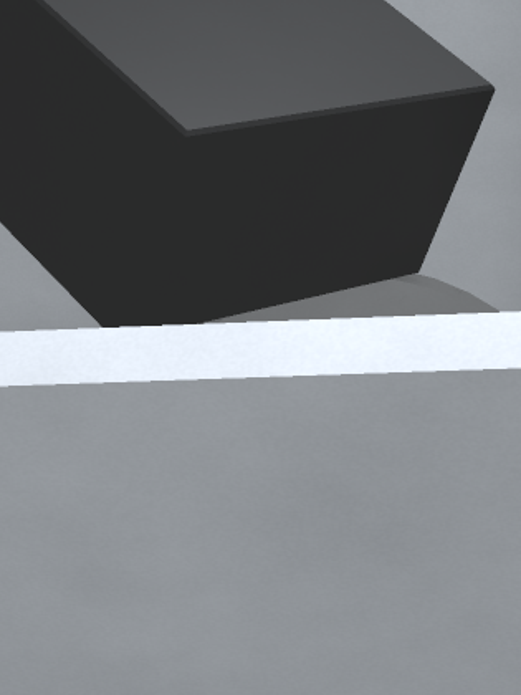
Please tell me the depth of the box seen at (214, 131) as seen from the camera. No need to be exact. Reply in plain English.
15 inches, roughly.
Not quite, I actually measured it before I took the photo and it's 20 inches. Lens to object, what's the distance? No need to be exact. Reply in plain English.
20 inches from the camera.
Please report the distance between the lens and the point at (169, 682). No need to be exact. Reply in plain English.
The camera is 20 inches from the point at (169, 682).
